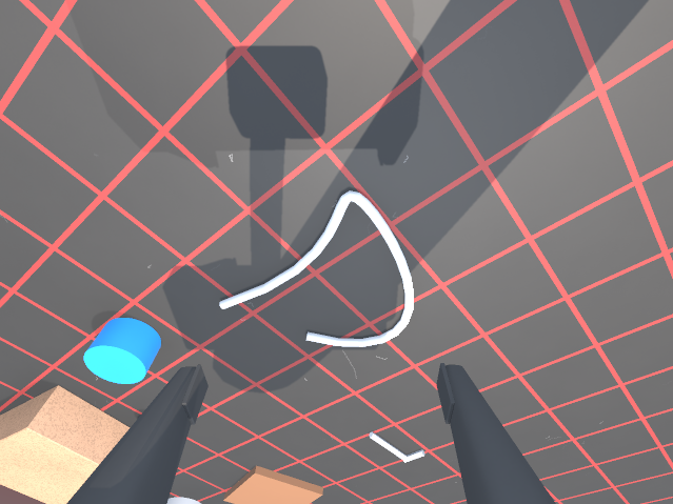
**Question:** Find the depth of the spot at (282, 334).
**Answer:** ~10.5 inches.

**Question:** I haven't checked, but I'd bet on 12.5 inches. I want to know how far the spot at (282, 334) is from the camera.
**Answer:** ~10.5 inches.

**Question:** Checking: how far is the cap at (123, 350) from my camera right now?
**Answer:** ~9.5 inches.

